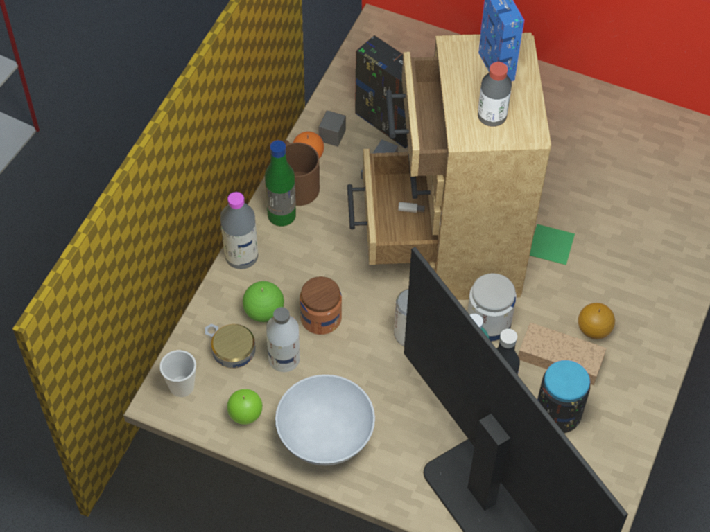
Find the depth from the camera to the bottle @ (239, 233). Roughly 2.85 m from the viewpoint.
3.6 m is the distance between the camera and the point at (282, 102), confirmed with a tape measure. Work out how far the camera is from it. I'll go with the given 3.6 m.
